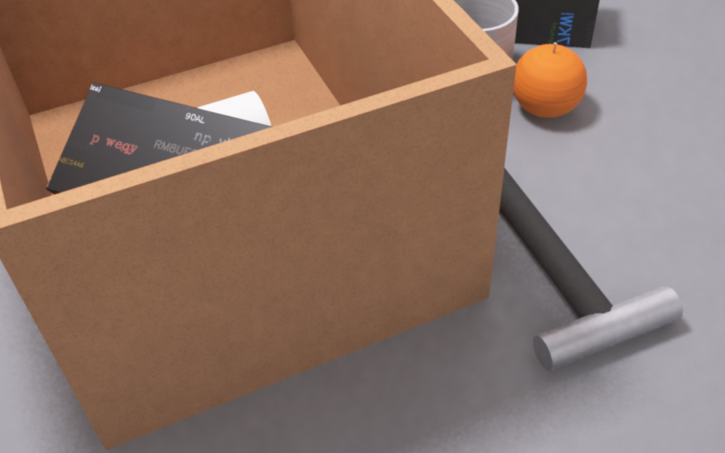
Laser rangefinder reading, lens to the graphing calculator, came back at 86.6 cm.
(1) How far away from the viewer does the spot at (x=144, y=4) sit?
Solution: Approximately 78.8 cm.
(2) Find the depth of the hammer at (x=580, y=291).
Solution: Approximately 61.6 cm.
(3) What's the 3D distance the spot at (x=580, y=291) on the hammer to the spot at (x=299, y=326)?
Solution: Approximately 21.2 cm.
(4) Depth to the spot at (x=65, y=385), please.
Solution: Roughly 60.6 cm.
